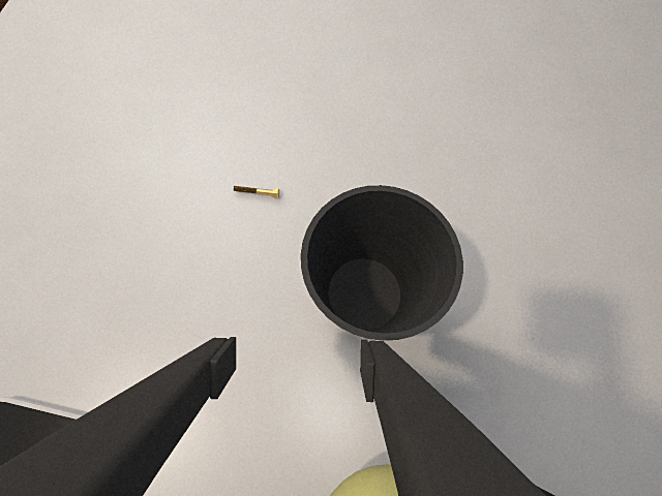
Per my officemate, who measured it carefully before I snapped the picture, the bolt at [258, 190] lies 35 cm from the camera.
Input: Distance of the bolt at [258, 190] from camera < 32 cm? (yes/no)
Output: No
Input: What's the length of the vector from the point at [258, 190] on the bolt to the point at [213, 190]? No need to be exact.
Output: 4 cm
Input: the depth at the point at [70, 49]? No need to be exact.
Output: 41 cm
